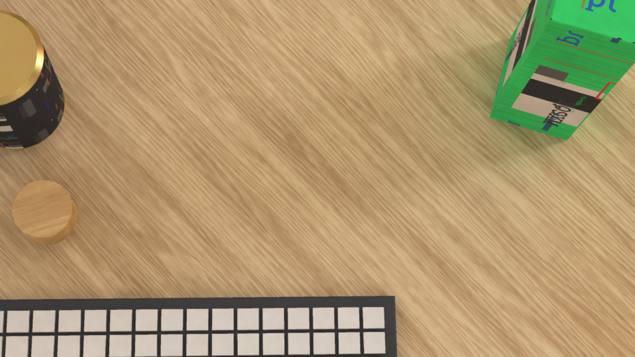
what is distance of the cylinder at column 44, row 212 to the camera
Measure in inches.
~34.9 inches
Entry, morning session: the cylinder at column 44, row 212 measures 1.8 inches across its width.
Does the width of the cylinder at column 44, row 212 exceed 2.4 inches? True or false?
false
